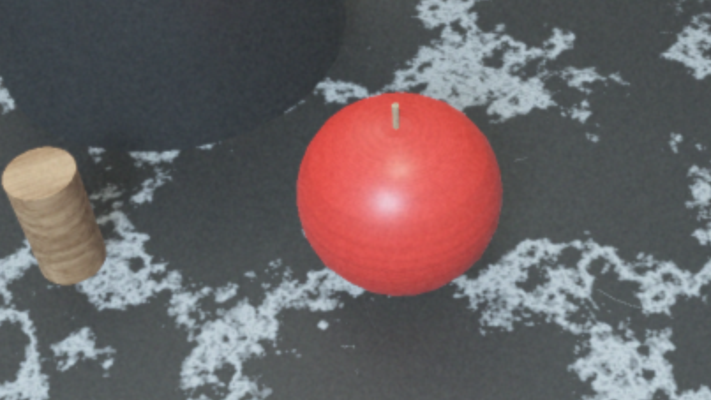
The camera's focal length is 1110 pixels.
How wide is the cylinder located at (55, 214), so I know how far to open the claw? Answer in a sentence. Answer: The cylinder located at (55, 214) has a width of 25 millimeters.
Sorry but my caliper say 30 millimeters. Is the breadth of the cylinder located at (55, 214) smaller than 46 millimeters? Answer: Yes
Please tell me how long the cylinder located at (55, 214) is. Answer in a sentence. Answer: Along its longest axis, the cylinder located at (55, 214) measures 65 millimeters.
